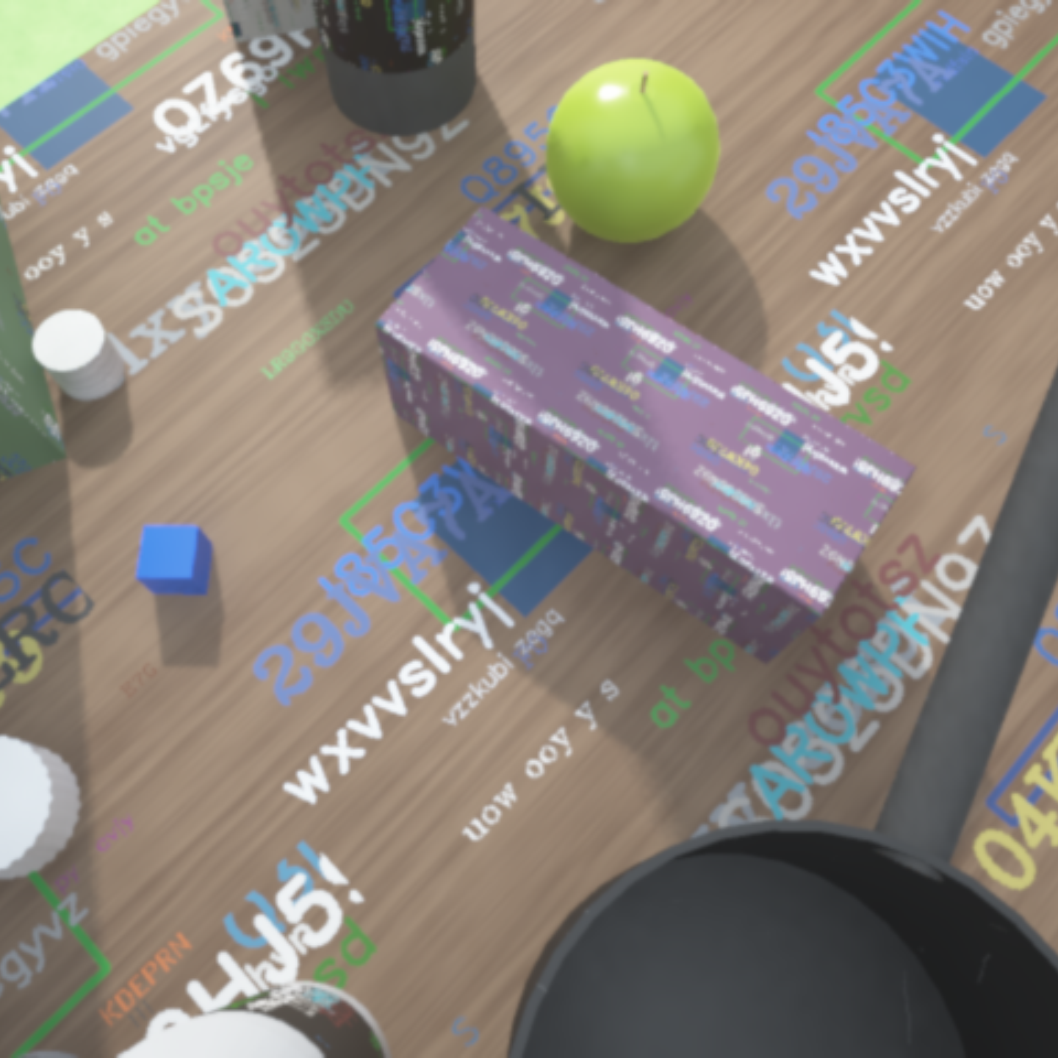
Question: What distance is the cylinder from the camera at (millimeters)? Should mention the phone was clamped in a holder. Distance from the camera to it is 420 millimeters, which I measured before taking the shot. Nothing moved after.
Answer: 420 millimeters

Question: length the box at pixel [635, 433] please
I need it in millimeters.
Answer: 193 millimeters

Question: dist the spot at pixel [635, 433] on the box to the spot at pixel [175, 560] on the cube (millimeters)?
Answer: 189 millimeters

